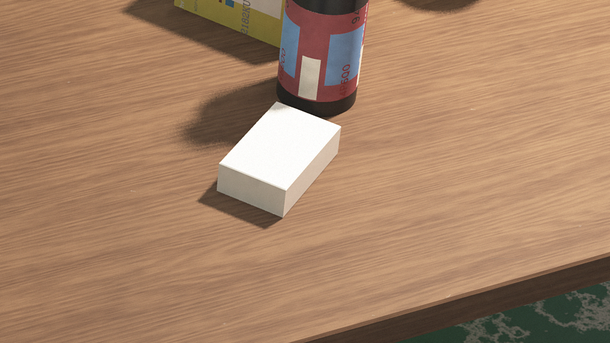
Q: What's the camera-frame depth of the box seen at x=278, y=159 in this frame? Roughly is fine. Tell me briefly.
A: Roughly 5 feet.
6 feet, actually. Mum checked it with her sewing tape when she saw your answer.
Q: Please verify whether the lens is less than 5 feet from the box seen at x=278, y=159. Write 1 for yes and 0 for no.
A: 0
